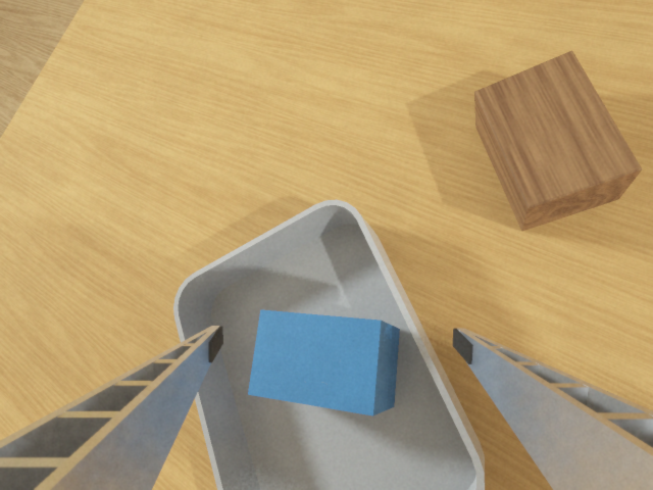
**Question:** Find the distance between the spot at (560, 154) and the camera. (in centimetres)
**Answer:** 18.9 cm.

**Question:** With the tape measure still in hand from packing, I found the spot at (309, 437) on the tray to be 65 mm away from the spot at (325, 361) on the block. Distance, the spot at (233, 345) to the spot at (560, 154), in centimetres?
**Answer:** 20.4 cm.

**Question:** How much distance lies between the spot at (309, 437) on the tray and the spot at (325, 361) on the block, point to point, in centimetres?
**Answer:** 6.5 cm.

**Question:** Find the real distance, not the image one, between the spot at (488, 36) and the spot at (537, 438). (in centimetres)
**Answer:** 24 cm.

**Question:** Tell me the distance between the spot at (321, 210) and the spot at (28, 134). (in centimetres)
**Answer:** 33.3 cm.

